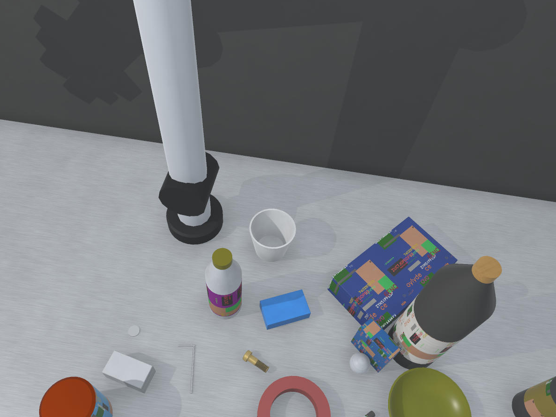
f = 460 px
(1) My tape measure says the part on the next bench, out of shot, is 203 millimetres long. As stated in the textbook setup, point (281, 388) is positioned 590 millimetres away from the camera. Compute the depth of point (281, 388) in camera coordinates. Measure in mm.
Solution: 590
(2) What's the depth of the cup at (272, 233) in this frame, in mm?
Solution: 729
